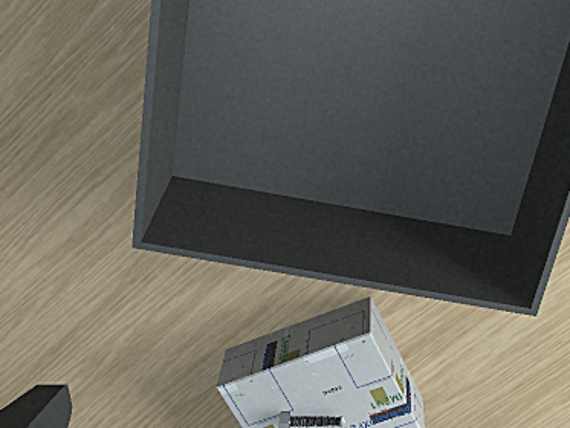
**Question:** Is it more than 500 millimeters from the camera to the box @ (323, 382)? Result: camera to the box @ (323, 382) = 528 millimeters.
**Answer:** yes

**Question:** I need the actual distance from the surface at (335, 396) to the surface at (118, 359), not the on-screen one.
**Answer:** about 143 millimeters

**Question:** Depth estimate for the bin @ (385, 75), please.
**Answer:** about 482 millimeters

